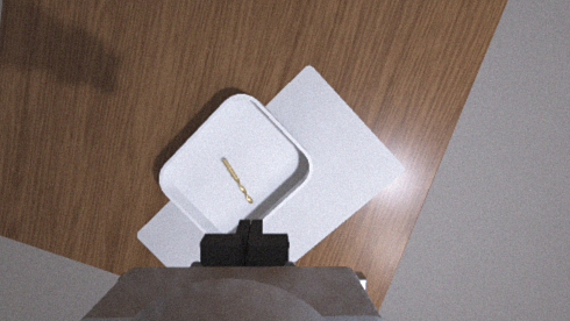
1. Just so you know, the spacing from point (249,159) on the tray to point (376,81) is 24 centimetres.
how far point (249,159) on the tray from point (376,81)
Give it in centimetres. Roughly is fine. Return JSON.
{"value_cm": 24}
